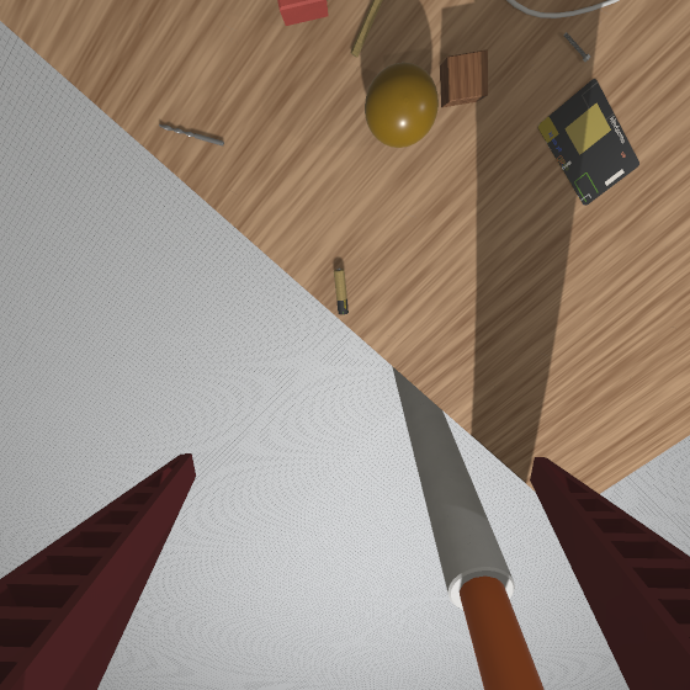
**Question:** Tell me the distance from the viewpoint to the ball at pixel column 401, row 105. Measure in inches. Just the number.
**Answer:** 11

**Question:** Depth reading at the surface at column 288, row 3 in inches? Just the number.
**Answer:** 11

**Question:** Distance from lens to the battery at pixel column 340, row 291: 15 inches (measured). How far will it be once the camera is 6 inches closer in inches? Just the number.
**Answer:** 9

